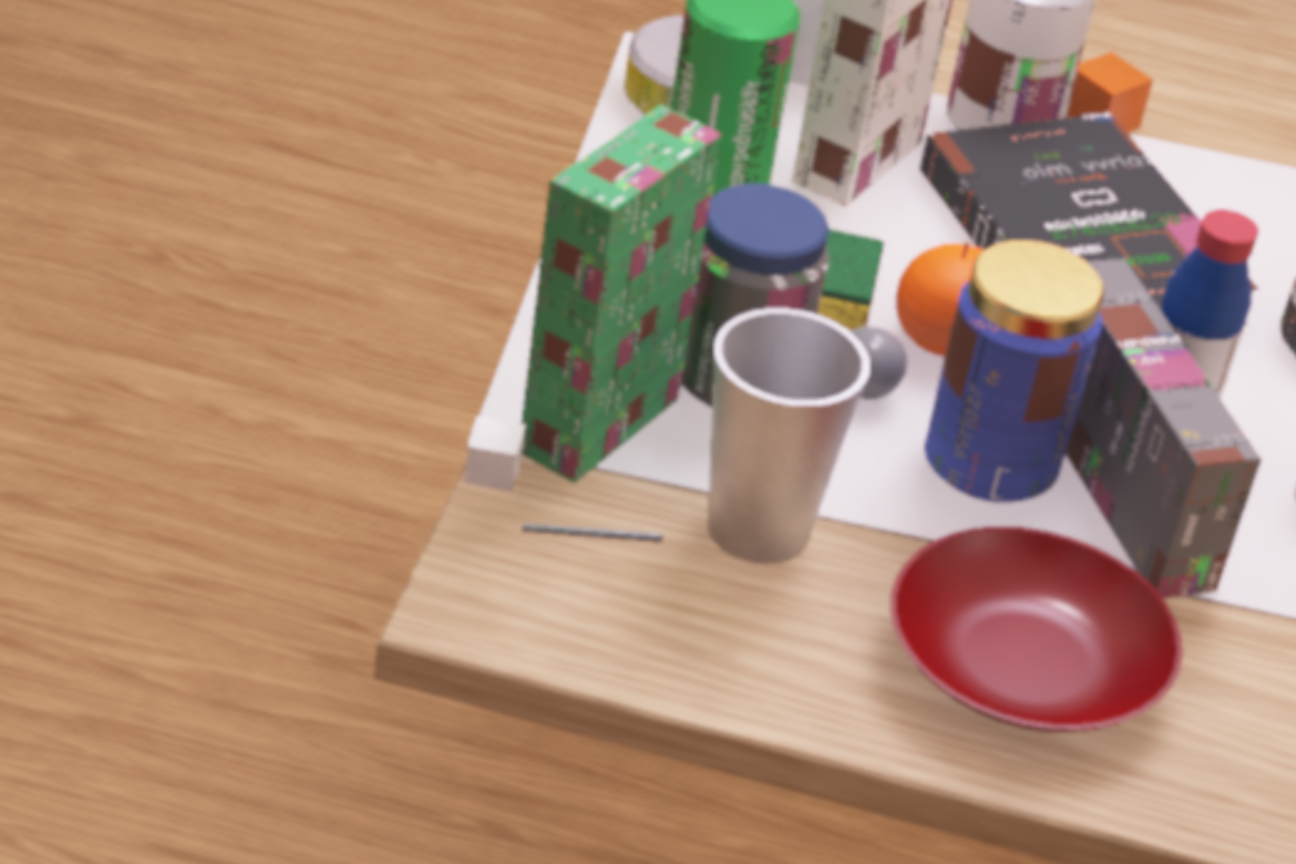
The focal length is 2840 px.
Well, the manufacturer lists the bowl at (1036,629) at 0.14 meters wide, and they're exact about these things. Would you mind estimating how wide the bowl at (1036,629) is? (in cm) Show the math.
Actual span = 14.0 cm (from the question)
There's nothing to calculate: the width is 14.0 cm.
